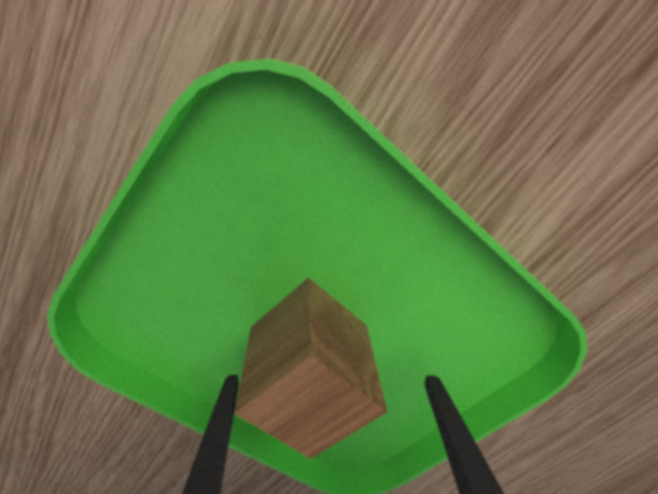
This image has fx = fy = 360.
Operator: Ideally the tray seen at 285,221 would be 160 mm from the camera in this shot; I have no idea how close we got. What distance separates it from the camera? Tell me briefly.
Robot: About 129 mm.
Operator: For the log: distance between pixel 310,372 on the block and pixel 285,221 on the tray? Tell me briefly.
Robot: Close to 52 mm.
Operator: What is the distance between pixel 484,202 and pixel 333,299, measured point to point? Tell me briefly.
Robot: Around 66 mm, point to point.
